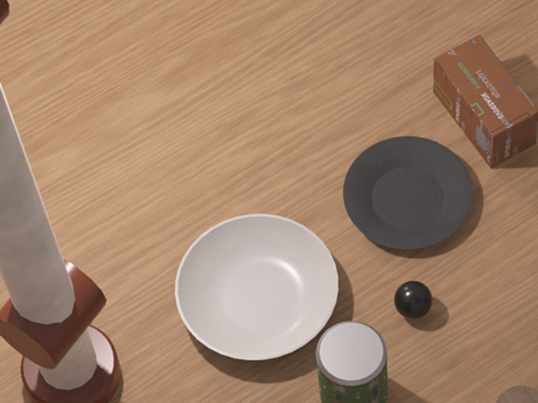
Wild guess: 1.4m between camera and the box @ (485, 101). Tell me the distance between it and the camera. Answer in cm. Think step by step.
Actual size ≈ 14.3 cm
Opposite edges: (448, 51), (522, 150)
Size in pixels = √((522 − 448)² + (150 − 51)²) = 124 px
Focal length ≈ 1990 px
Depth = focal length × actual size / size in pixels = 1990 × 14.3 / 124 = 229.5 cm
